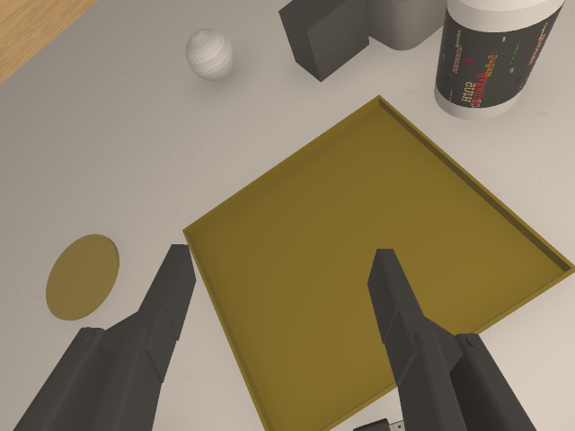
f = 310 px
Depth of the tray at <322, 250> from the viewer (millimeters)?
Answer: 265 millimeters
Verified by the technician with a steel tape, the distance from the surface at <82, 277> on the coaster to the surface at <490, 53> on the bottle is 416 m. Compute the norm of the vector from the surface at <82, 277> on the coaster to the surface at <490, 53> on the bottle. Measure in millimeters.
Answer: It looks closer to 416 millimeters, so I'd double-check that 416 m.
